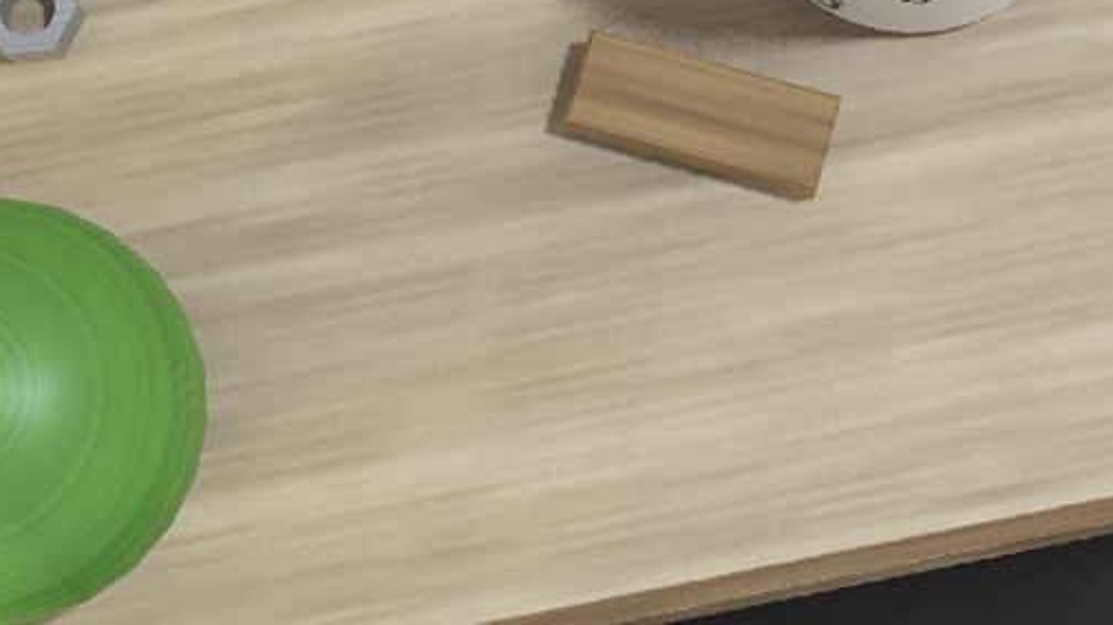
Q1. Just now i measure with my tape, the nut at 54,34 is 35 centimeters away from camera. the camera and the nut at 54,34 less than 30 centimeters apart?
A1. nope

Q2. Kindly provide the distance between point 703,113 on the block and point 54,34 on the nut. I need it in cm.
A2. about 8.6 centimeters

